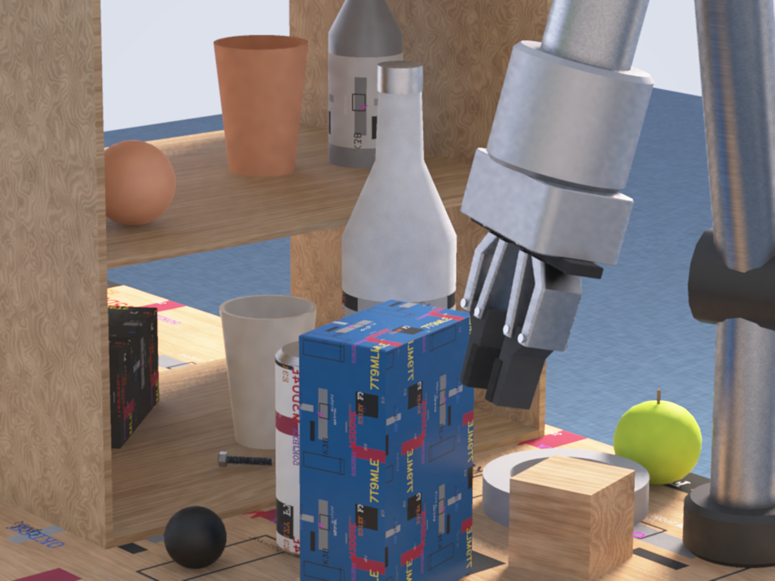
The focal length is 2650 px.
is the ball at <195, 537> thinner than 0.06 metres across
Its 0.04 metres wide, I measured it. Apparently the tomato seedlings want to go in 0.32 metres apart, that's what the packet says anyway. Yes
